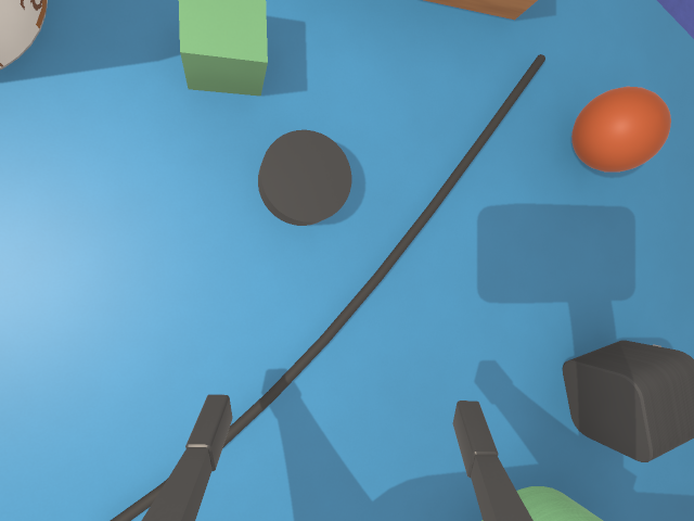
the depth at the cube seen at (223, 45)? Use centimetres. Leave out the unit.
13.8

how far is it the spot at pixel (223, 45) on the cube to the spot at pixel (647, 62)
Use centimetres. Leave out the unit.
25.4

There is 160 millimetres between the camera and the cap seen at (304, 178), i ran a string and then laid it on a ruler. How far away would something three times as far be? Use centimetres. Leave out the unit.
48

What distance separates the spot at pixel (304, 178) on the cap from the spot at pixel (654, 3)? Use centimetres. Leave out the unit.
25.7

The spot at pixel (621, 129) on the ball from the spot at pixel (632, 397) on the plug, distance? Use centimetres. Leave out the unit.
12.5

